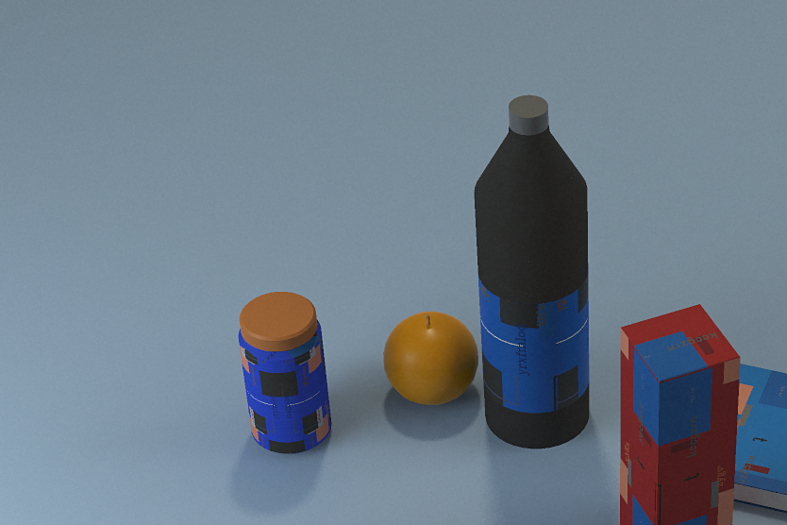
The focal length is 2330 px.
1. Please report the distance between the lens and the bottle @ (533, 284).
1.81 m
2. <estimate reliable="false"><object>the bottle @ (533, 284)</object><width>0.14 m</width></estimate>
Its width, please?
0.09 m
